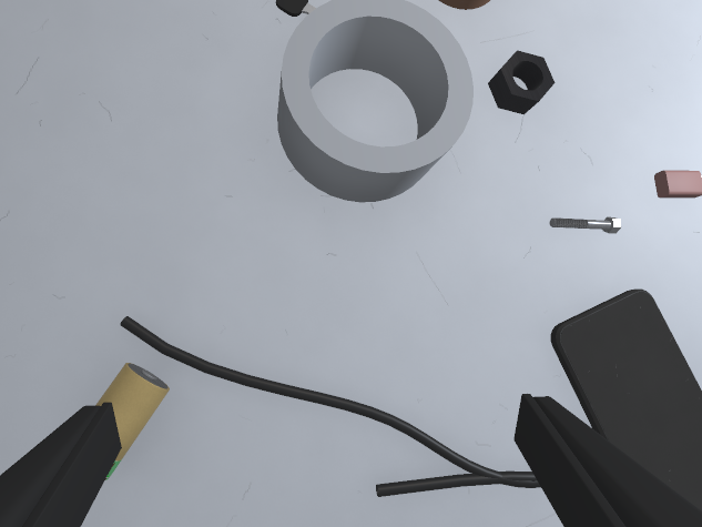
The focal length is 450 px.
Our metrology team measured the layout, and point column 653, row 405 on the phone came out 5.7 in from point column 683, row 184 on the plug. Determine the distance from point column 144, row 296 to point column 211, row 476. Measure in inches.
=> I get 4 in.
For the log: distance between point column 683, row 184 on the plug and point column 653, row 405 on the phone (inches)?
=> Straight line: 5.7 in.
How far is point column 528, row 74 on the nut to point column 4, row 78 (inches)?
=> It comes to 12.8 in.
